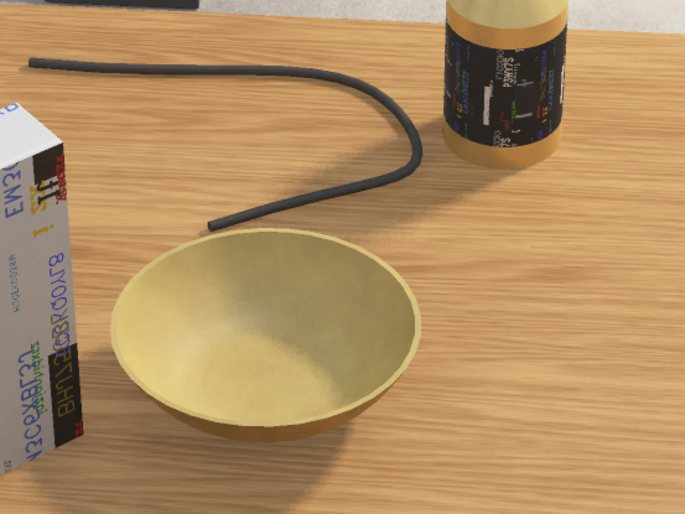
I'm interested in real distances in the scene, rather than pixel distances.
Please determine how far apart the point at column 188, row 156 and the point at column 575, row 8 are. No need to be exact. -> Just about 145 cm.
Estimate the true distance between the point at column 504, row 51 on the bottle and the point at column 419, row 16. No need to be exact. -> Straight line: 145 cm.
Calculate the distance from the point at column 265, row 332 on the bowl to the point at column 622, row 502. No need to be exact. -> roughly 21 cm
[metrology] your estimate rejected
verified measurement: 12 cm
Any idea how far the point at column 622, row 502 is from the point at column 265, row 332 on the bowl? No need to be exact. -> The answer is 12 cm.
